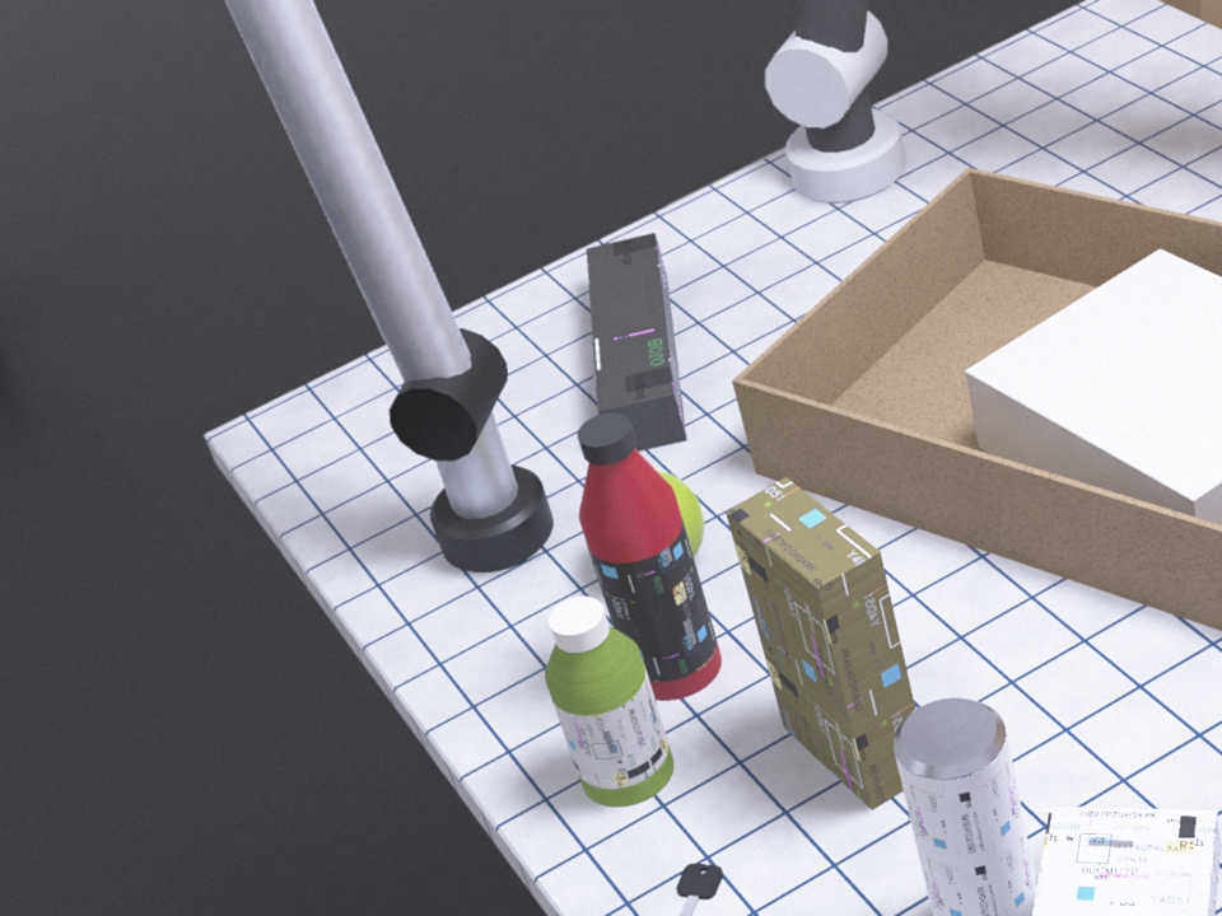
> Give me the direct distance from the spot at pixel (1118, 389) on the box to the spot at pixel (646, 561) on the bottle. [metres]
approximately 0.31 m
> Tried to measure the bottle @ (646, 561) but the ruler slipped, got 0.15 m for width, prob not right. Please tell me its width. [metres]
approximately 0.05 m
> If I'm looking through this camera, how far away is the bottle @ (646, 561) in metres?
approximately 1.31 m
